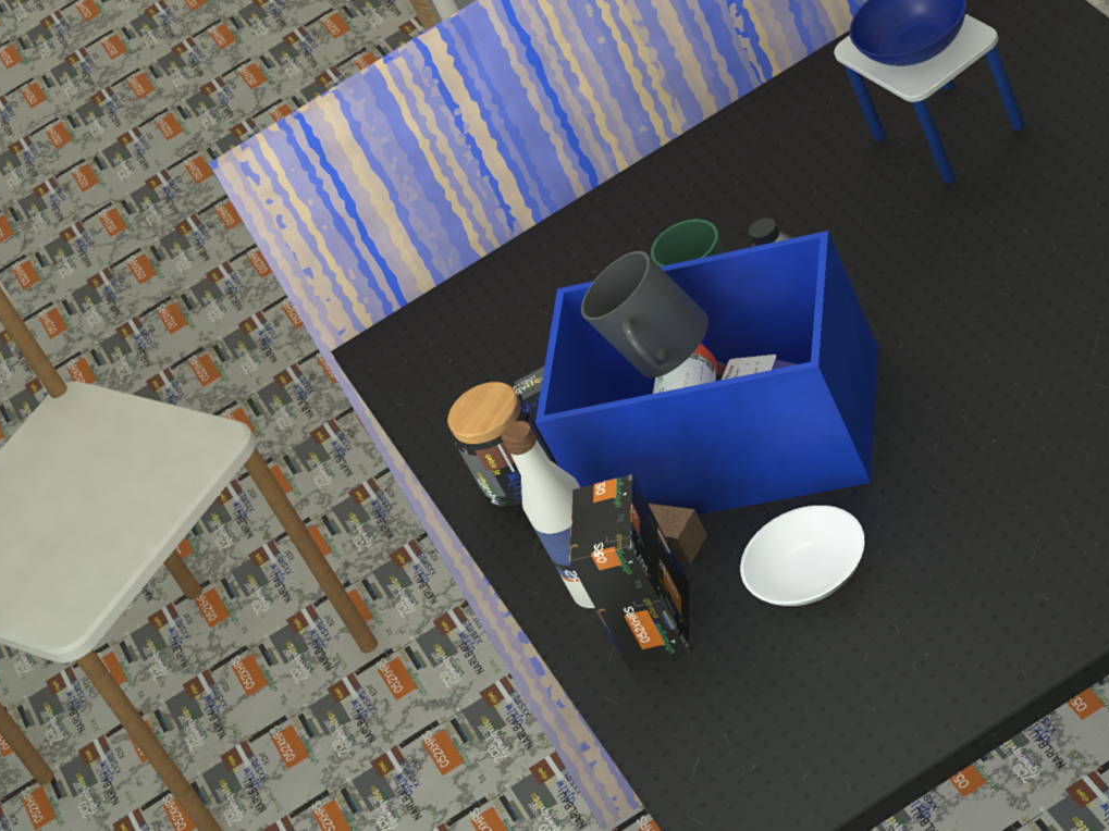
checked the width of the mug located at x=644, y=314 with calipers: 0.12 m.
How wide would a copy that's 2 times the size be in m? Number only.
0.24
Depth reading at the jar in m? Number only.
4.41
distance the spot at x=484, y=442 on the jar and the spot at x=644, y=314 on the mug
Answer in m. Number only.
0.32
